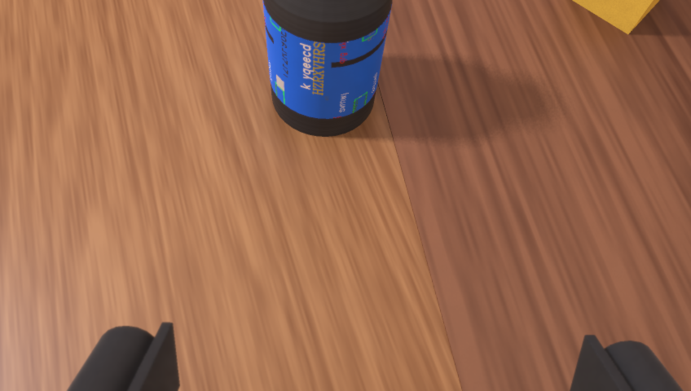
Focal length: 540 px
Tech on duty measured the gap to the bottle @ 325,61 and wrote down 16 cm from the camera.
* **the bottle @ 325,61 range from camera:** 16 cm
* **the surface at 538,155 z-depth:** 19.7 cm
